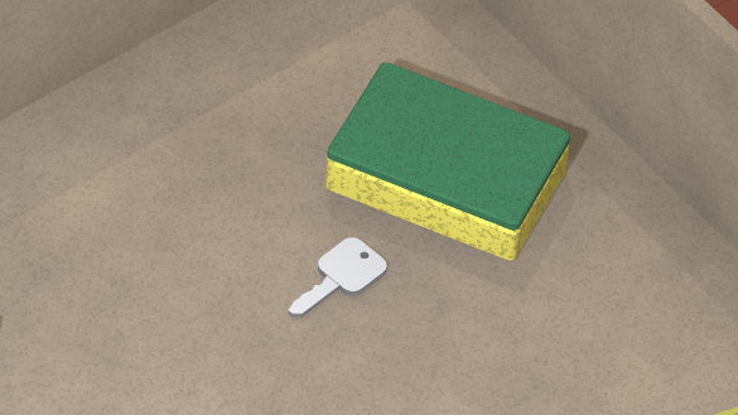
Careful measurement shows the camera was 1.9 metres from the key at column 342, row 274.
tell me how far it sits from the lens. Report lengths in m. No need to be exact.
1.9 metres
